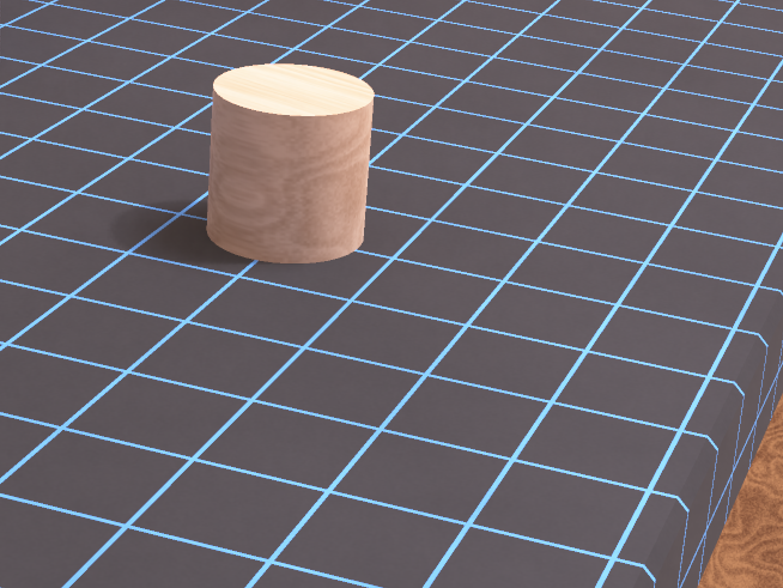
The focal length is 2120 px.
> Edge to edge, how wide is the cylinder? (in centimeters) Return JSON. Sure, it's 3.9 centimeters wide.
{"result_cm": 3.9}
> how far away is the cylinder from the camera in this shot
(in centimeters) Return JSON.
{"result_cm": 51.4}
